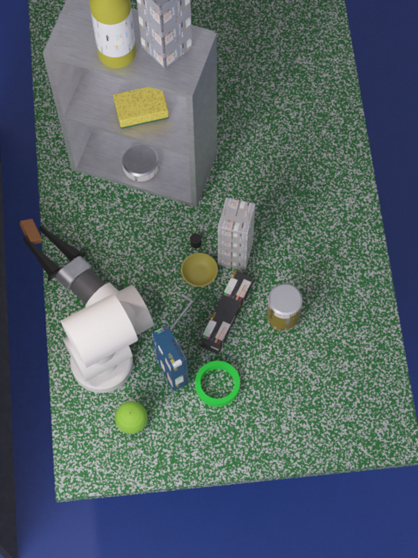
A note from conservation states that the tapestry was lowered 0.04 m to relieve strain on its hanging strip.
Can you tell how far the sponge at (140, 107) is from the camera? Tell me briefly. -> The distance from the camera to the sponge at (140, 107) is 2.6 m.
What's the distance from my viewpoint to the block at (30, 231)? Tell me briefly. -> The distance between the lens and the block at (30, 231) is 2.72 m.
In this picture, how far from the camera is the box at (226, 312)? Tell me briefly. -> Measured from the camera, the box at (226, 312) is 2.69 m away.
